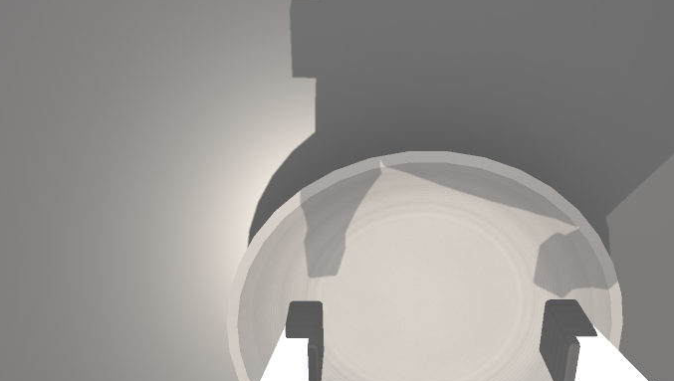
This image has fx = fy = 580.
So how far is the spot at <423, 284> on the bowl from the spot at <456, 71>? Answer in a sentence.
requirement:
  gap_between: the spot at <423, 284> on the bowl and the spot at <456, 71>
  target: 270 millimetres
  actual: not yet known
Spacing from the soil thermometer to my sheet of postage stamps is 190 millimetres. Measured point to point, the spot at <423, 284> on the bowl and the spot at <456, 71> are 65 millimetres apart.
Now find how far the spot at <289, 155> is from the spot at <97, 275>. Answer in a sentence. The distance from the spot at <97, 275> to the spot at <289, 155> is 74 millimetres.
